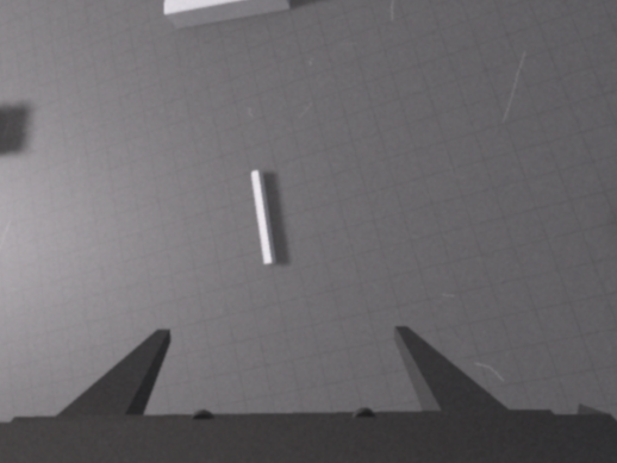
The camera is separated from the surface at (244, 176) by 11 inches.
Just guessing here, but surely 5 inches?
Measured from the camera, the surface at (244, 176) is 11 inches away.
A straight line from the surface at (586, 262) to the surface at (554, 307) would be 1 inch long.
